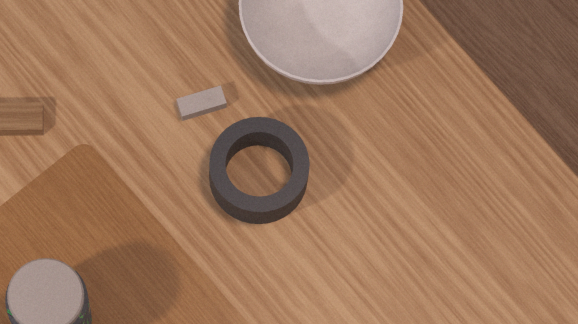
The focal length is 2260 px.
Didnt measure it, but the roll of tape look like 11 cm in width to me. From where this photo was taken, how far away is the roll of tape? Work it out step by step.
Physical span ≈ 11.1 cm
Edges: (209, 170), (308, 170)
Span in pixels = 308 - 209 = 99 px
Distance = focal length · physical span / span in pixels = 2260 · 11.1 / 99 = 253.4 cm
